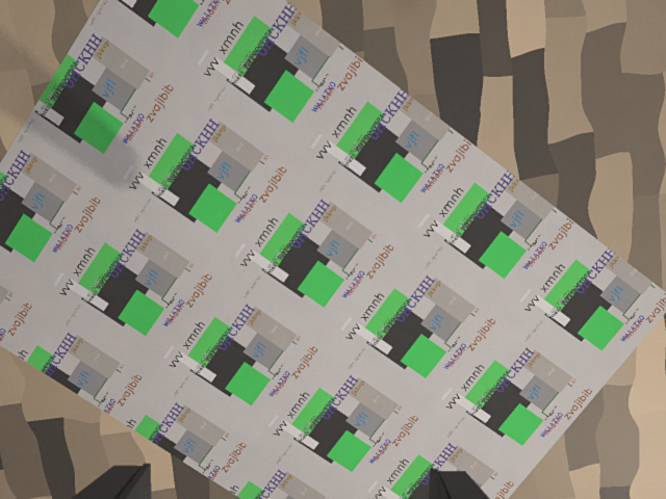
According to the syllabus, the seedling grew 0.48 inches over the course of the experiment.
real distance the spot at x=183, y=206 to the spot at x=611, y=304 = 8 inches
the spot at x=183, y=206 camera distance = 8 inches
